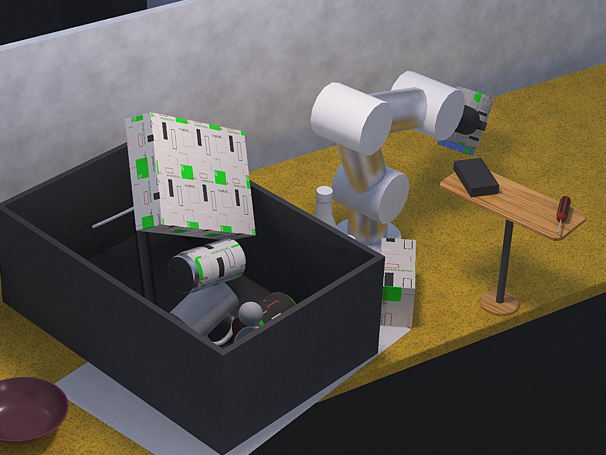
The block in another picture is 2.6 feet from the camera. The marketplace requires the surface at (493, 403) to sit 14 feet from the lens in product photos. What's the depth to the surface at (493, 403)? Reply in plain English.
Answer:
13.7 feet from the camera.
